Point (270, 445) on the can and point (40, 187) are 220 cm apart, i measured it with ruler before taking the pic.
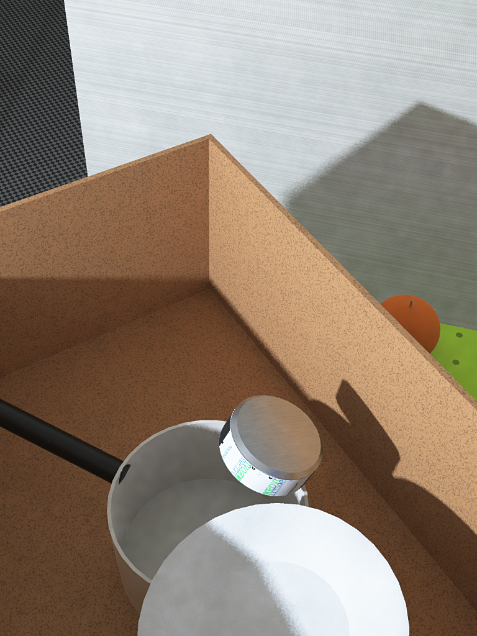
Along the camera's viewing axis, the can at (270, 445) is 74.2 cm out.
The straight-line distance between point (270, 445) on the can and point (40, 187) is 220 cm.
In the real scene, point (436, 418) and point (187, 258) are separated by 39.9 cm, point to point.
